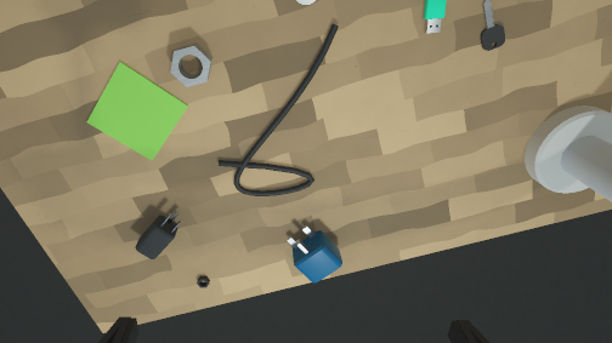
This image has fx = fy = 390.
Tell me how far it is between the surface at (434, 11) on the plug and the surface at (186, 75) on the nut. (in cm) 22.2 centimetres
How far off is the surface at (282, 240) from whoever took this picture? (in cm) 44.8 centimetres
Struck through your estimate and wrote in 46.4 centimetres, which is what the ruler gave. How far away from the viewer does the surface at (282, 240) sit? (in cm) 46.4 centimetres
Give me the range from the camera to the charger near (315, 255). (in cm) 43.4 centimetres
